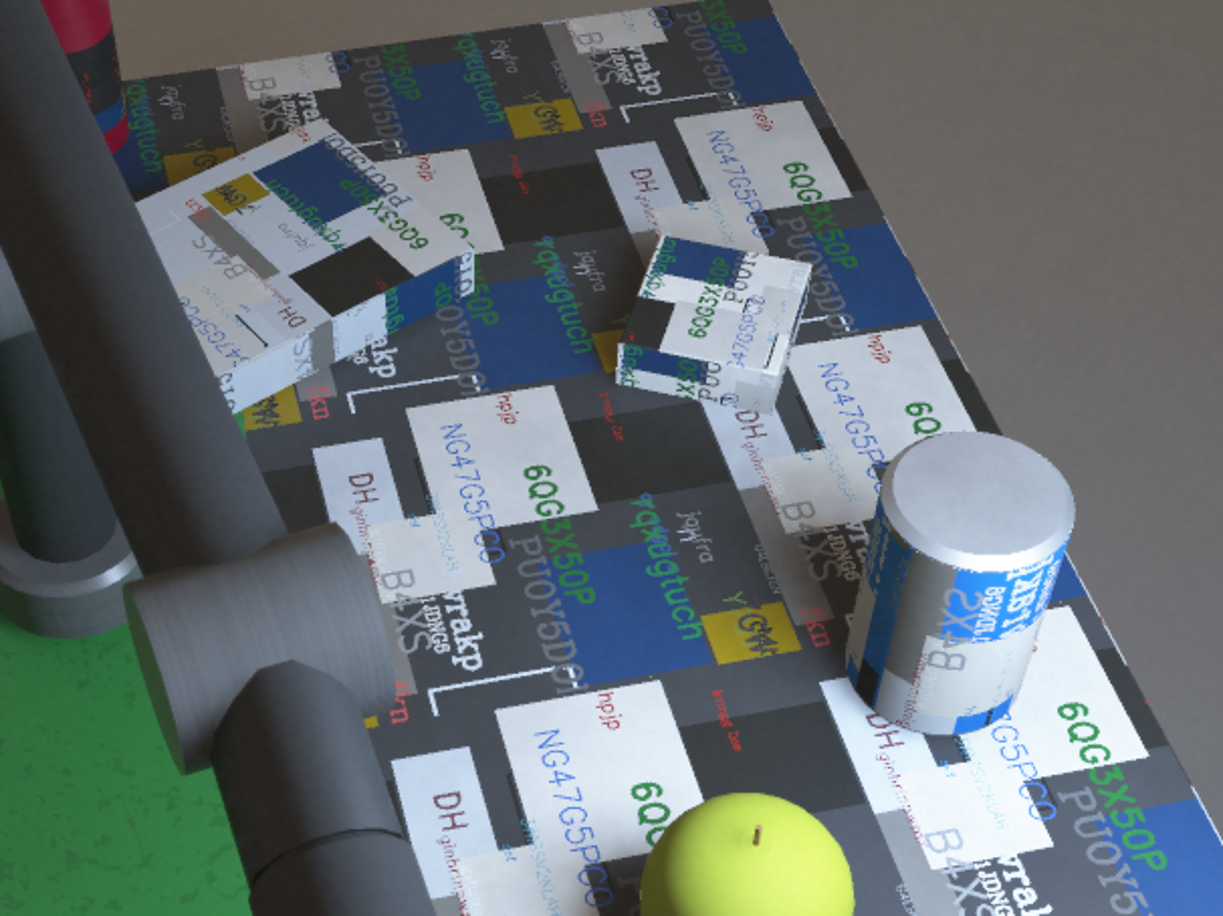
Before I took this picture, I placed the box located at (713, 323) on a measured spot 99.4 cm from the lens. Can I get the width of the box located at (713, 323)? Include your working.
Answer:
Distance from the camera: about 99.4 cm, as given
Opposite edges: (632, 306), (794, 340)
Apparent size = sqrt((794 - 632)^2 + (340 - 306)^2) = 166 px
Focal length: about 2120 px
Real size = distance from the camera * apparent size / focal length = 99.4 * 166 / 2120 = 7.8 cm
